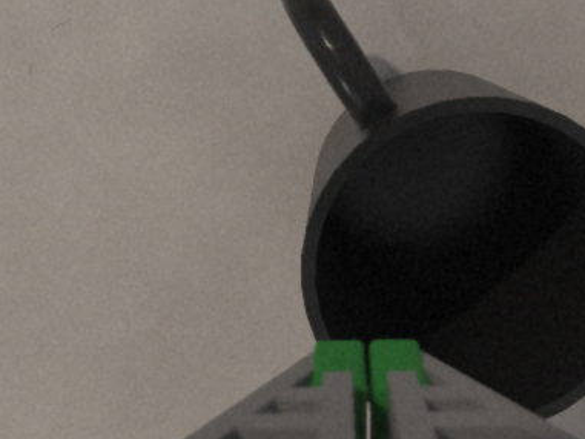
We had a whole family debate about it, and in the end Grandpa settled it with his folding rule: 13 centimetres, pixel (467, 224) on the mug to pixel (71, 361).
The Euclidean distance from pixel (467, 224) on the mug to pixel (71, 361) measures 13 centimetres.
